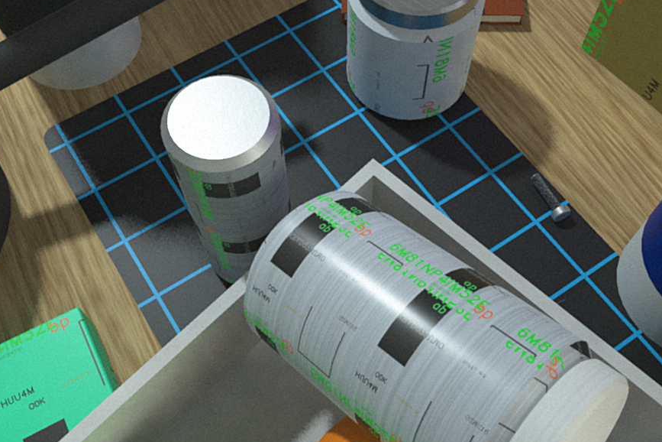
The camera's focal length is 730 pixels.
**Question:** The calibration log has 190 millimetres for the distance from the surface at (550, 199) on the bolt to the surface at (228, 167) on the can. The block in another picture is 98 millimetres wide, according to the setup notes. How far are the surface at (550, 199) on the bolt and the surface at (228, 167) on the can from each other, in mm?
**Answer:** 190 millimetres.

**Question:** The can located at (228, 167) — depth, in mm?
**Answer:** About 268 millimetres.

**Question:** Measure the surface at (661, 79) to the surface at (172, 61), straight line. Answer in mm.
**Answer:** About 282 millimetres.

